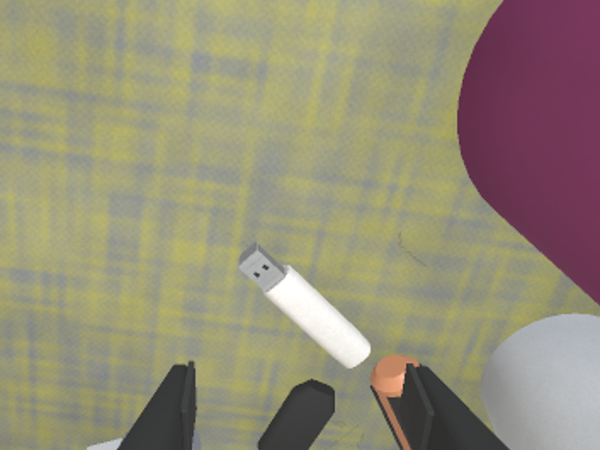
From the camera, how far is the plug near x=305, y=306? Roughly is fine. around 16 cm
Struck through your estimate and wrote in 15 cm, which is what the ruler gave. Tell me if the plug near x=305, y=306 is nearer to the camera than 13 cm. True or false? false
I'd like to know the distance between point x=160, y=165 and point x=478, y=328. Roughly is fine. around 11 cm
